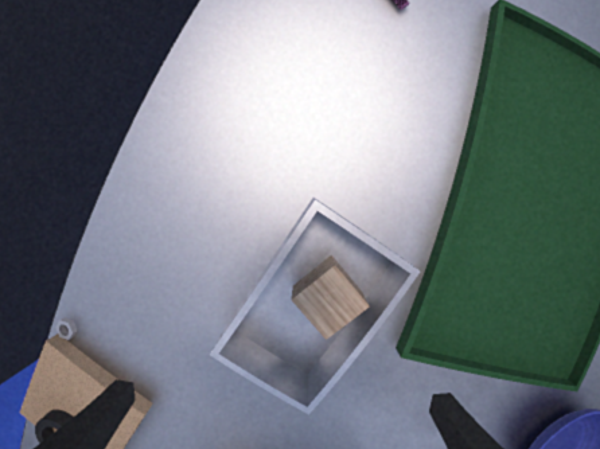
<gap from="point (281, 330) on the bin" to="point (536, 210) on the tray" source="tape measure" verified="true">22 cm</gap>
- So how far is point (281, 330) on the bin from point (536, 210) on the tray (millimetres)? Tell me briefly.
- 220 millimetres, as you mentioned.
